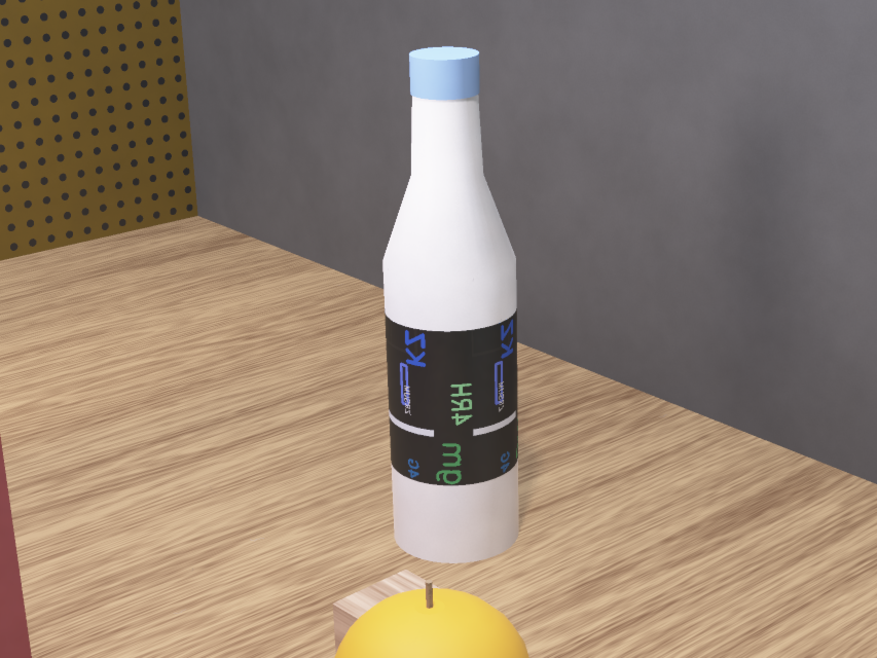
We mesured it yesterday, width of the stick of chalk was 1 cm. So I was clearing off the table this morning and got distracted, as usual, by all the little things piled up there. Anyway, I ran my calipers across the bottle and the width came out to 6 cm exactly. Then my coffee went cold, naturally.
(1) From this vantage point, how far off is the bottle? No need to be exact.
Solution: 69 cm
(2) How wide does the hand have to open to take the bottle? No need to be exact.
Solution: 6 cm
